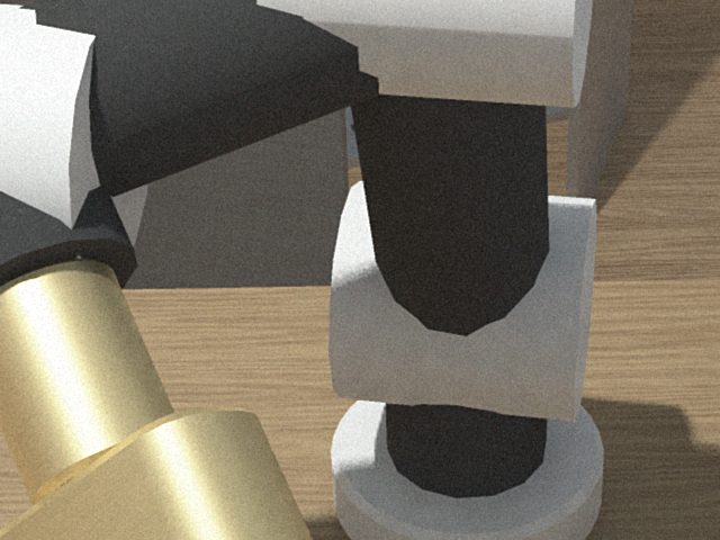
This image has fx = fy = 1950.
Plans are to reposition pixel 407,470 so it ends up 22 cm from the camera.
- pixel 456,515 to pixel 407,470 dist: 3.5 cm
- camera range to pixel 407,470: 95.4 cm
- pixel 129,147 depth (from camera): 70.9 cm
